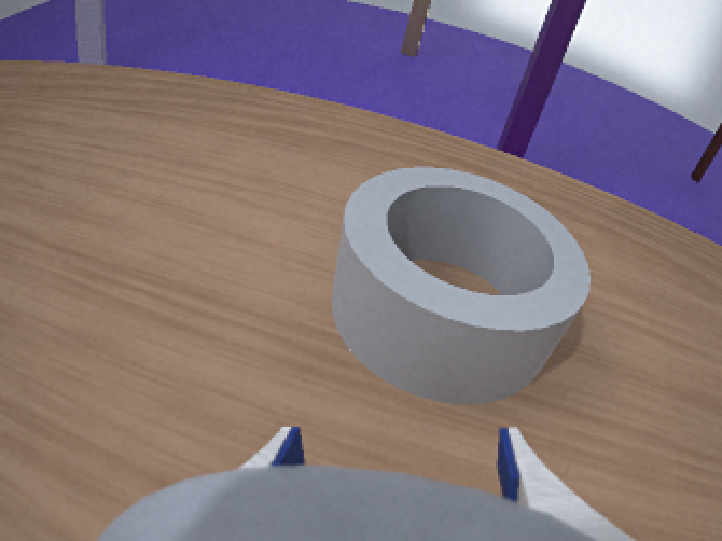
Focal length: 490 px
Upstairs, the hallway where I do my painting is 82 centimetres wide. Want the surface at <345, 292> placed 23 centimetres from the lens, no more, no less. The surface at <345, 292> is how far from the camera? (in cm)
roughly 20.3 cm
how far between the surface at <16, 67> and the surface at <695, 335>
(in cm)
roughly 70.2 cm
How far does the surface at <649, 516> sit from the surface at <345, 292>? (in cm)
roughly 16.3 cm
